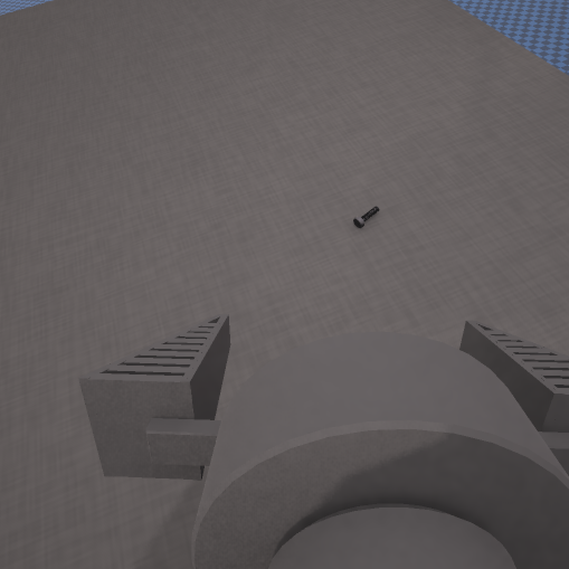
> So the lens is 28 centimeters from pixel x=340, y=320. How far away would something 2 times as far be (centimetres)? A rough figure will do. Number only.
56
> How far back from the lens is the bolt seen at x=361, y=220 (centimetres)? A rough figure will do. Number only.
32
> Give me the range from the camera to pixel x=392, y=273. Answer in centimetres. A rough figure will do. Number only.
30
